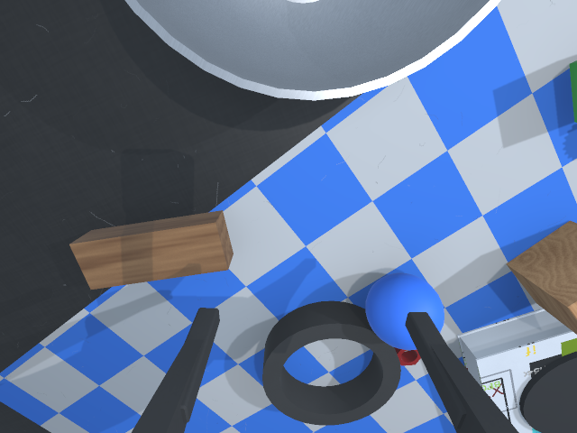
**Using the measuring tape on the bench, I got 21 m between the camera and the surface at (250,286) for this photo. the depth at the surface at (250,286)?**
That 21 m doesn't fit this picture. I'd estimate 20.9 centimeters.

